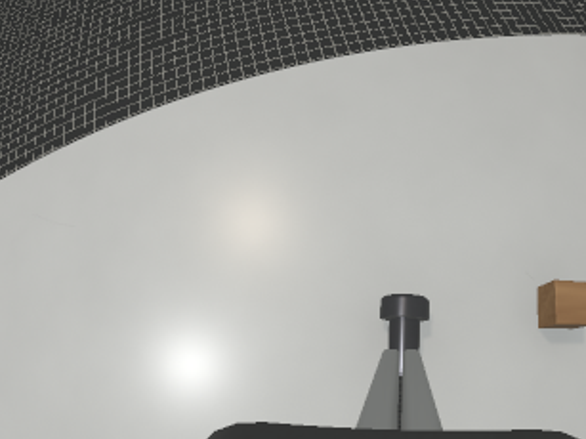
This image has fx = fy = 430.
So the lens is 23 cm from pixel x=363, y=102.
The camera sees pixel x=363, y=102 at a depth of 23 cm.
